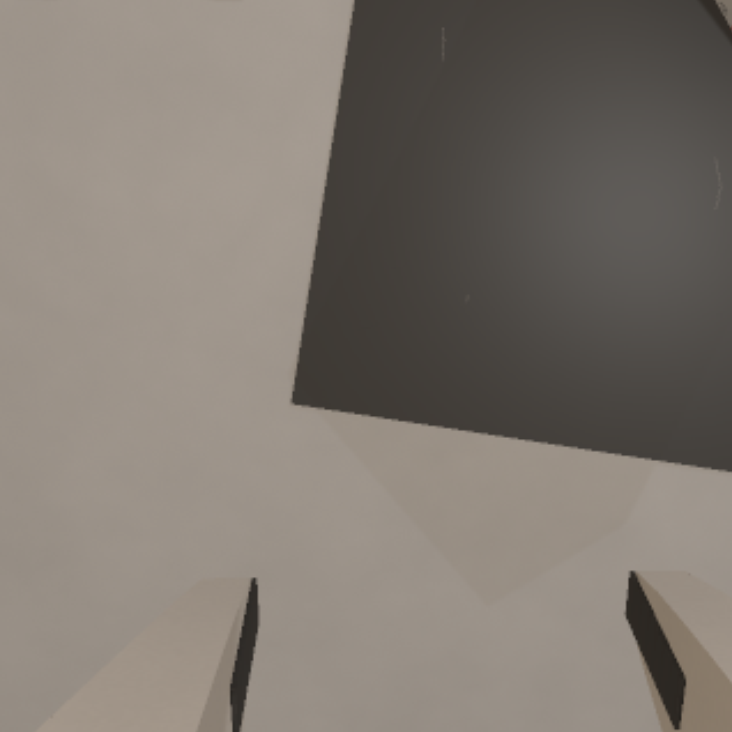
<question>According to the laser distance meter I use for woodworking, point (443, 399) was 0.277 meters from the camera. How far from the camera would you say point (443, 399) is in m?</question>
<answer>0.277 meters.</answer>
